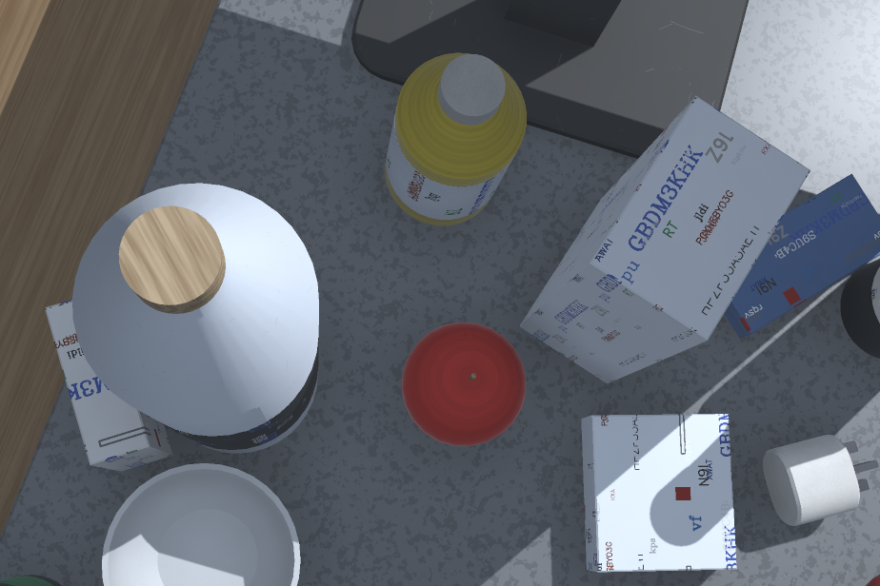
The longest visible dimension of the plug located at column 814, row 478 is 6 cm.
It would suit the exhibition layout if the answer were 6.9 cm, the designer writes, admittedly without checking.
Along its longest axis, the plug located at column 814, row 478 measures 6 cm.
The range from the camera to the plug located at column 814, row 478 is 63.8 cm.
